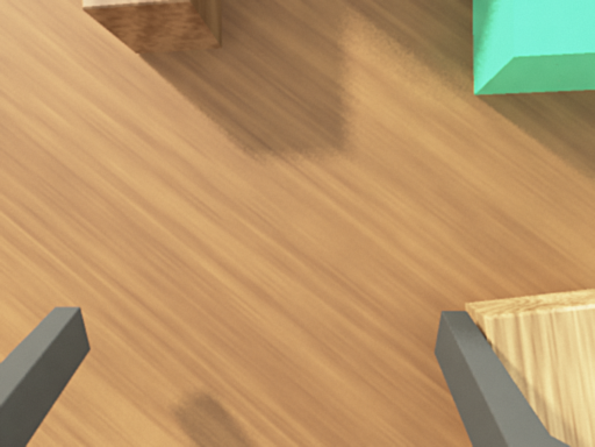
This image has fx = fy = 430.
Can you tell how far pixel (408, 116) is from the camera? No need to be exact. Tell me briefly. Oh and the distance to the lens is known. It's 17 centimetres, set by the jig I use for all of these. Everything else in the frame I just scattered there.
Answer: The distance from the camera to pixel (408, 116) is 17 centimetres.
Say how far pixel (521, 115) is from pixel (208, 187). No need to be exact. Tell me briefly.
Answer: As the crow flies, pixel (521, 115) to pixel (208, 187) is 13 centimetres.
